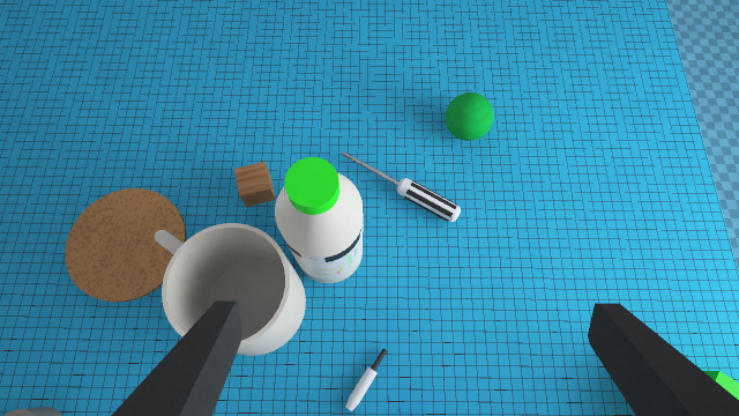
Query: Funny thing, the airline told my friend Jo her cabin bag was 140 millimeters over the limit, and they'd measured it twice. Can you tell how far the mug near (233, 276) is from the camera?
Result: 384 millimeters
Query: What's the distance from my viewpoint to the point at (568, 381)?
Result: 363 millimeters
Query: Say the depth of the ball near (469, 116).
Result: 398 millimeters
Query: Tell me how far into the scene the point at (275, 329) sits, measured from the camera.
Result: 304 millimeters
